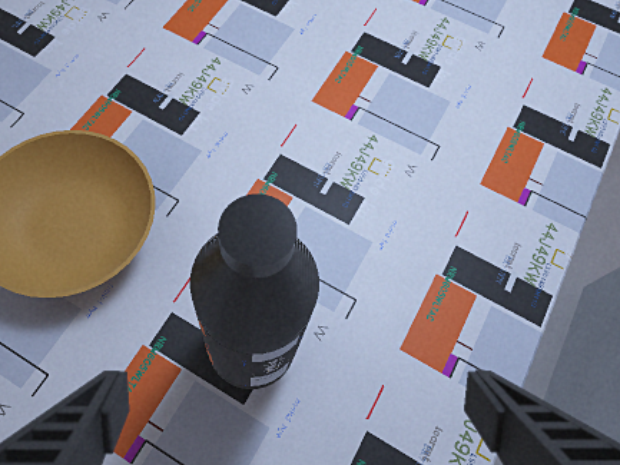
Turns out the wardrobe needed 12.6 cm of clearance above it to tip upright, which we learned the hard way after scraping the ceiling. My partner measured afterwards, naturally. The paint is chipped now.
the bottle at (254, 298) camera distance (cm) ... 22.7
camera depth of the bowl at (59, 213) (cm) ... 40.4
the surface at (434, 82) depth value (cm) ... 49.9
